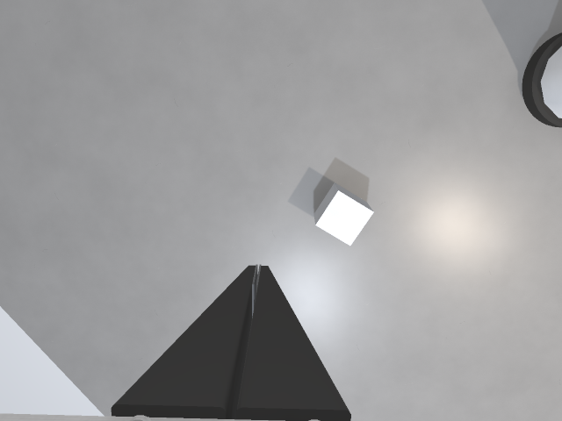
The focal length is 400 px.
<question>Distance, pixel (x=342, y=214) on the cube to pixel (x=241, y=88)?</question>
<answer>160 millimetres</answer>
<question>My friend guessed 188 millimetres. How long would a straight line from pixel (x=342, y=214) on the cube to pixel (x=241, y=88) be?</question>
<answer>160 millimetres</answer>
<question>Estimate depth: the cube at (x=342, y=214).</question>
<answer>381 millimetres</answer>
